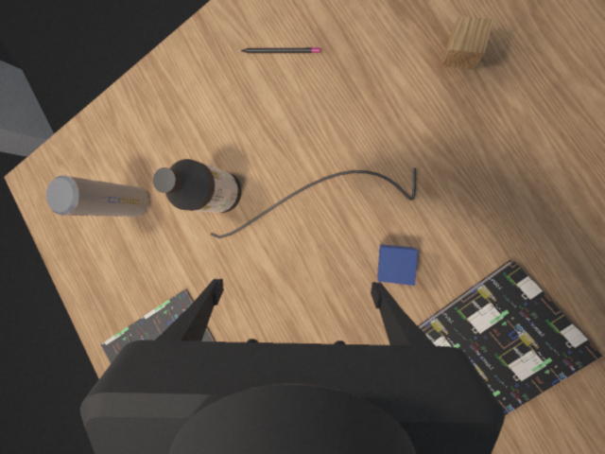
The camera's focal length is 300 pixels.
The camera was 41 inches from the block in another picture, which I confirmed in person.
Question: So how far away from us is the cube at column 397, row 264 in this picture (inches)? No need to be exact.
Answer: 15 inches.

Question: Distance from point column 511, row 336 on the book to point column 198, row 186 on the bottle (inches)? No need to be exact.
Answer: 17 inches.

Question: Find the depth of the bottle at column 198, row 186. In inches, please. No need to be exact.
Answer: 15 inches.

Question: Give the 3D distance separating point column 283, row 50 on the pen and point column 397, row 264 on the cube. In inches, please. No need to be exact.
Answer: 14 inches.

